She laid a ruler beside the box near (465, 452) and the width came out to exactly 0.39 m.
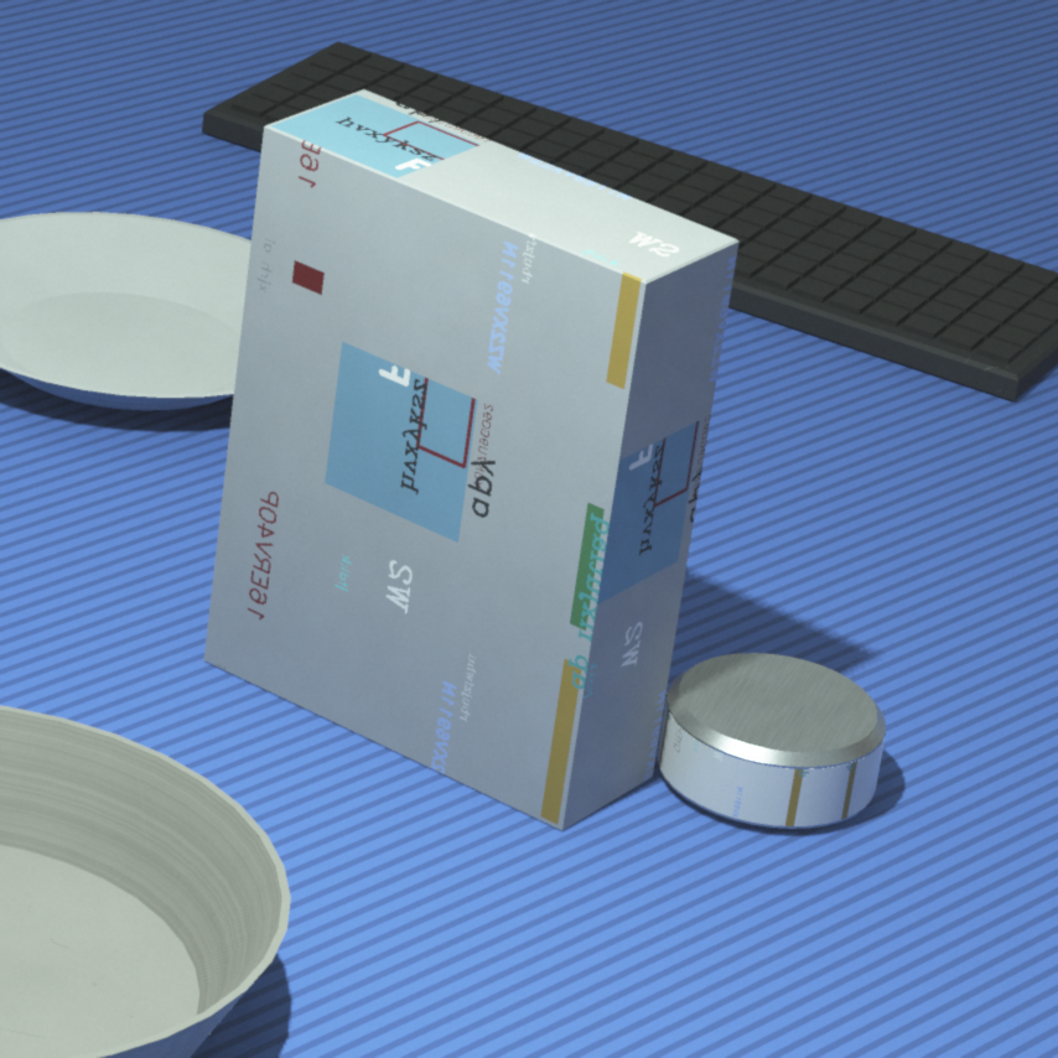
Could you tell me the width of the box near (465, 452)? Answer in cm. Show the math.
True span = 39.0 cm (given)
Answer: 39.0 cm
